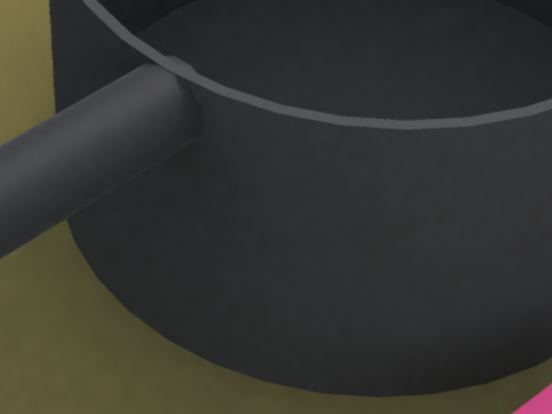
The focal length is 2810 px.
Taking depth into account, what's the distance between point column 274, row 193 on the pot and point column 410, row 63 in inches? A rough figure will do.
Around 6 inches, point to point.
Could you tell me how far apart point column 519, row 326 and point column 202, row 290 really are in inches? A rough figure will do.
Roughly 3 inches.
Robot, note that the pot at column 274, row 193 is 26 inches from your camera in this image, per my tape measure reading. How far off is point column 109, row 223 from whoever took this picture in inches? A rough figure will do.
The depth is 28 inches.
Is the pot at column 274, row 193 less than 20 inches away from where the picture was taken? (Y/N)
N
